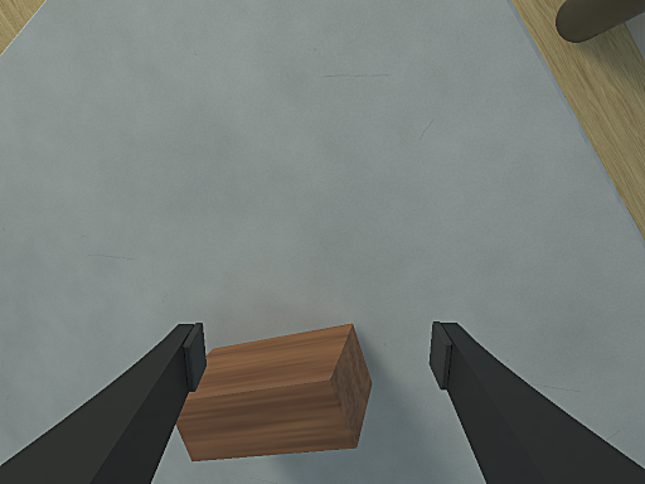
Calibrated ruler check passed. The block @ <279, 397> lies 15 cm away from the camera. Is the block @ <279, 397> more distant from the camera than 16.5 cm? No.
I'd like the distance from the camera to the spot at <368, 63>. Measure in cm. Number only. 15
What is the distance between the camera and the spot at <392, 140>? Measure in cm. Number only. 15.5
